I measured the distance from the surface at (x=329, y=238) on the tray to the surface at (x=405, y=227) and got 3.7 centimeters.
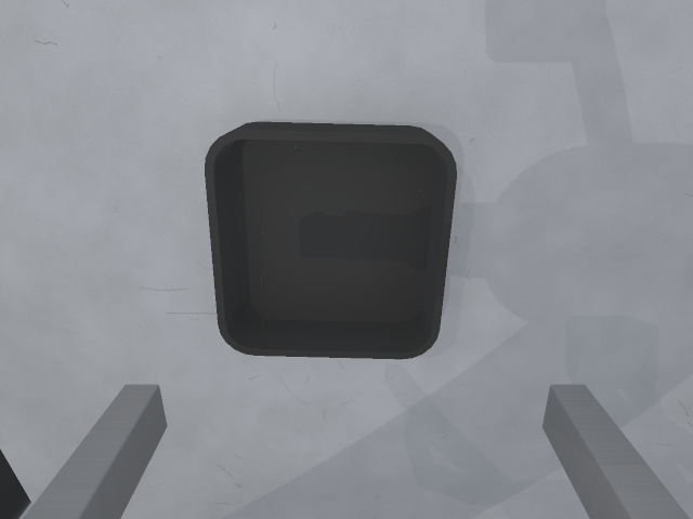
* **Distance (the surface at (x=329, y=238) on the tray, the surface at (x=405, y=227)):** 3.7 centimeters
